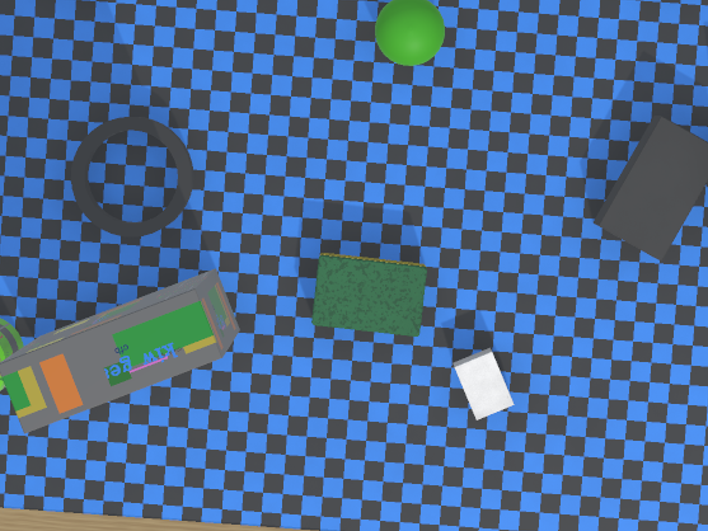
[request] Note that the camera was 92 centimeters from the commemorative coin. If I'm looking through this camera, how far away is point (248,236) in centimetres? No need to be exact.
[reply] about 179 centimeters
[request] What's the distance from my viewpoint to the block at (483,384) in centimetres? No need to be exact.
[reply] about 176 centimeters
